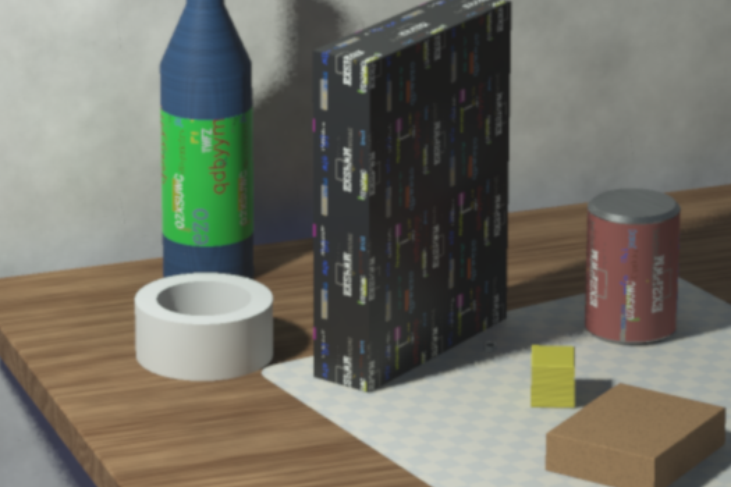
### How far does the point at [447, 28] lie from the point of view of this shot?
about 323 centimetres

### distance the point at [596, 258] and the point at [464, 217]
about 11 centimetres

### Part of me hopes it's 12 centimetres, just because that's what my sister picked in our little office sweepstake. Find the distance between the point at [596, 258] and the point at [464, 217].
about 11 centimetres

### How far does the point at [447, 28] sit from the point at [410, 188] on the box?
about 13 centimetres

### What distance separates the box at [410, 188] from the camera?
about 323 centimetres

